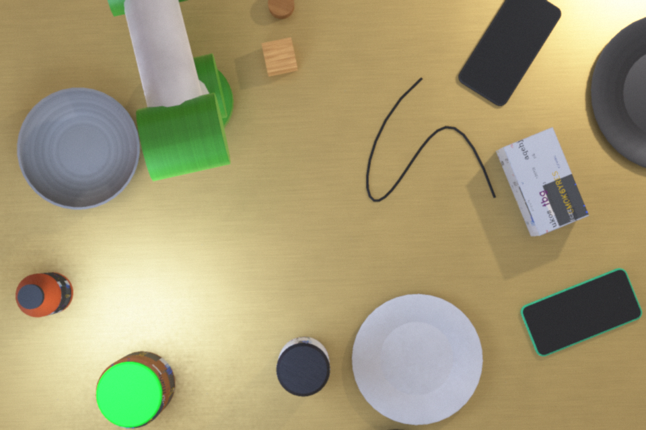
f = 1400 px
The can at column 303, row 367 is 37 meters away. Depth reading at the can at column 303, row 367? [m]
37 meters can't be right. It looks like about 1.7 meters.
